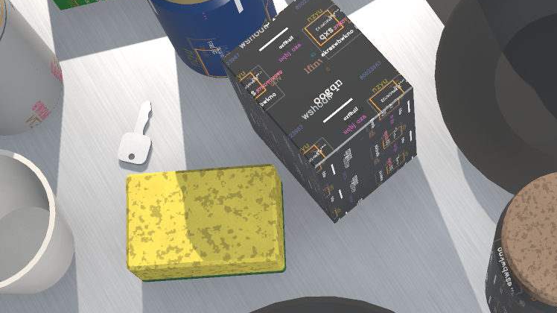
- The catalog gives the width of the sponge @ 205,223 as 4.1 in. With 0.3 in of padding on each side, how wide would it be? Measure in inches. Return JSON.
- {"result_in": 4.7}
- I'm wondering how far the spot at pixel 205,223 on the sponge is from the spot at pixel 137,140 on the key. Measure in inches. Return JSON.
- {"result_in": 4}
